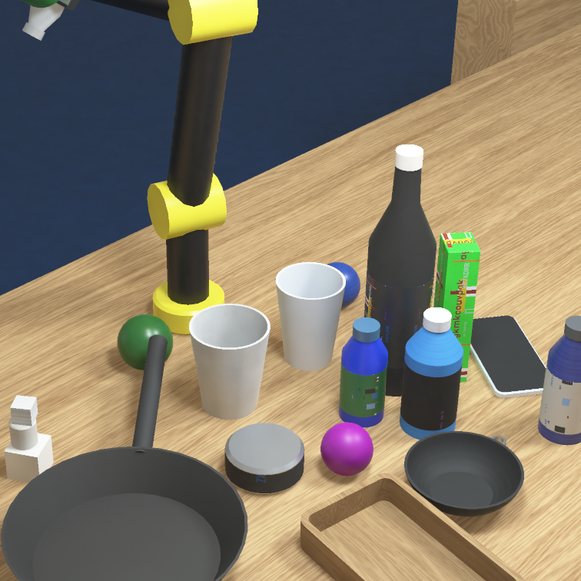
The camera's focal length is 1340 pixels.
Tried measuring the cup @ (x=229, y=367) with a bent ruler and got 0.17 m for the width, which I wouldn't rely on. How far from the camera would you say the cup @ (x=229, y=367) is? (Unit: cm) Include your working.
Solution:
Real span ≈ 7.6 cm
Endpoints: (195, 361), (263, 361)
Apparent span = 263 - 195 = 68 px
Distance from the camera = focal length · real span / apparent span = 1340 · 7.6 / 68 = 149.8 cm
